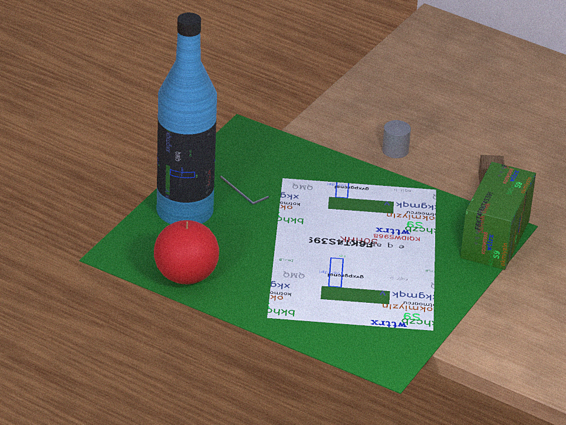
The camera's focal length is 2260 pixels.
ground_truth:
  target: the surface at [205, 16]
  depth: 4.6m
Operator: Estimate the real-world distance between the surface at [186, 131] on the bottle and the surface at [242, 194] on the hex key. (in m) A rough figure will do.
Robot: 0.2m.
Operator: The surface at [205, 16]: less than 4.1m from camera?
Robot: No.
